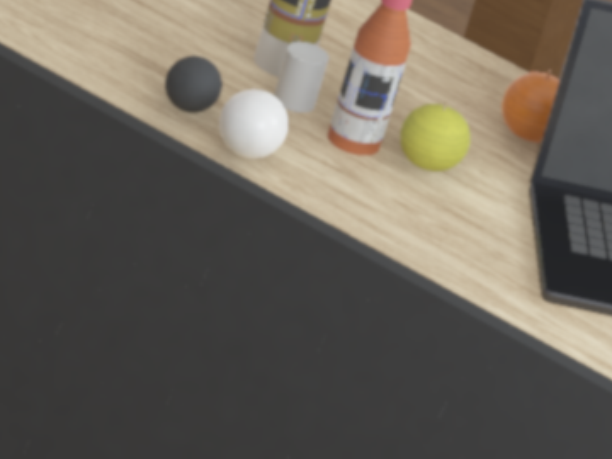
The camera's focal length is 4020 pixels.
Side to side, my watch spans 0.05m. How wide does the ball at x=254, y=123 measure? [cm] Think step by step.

Distance: about 390.1 cm
Edge pixels: (220, 124), (286, 124)
Apparent size = 286 - 220 = 66 px
Actual size = distance * apparent size / focal length = 390.1 * 66 / 4020 = 6.4 cm
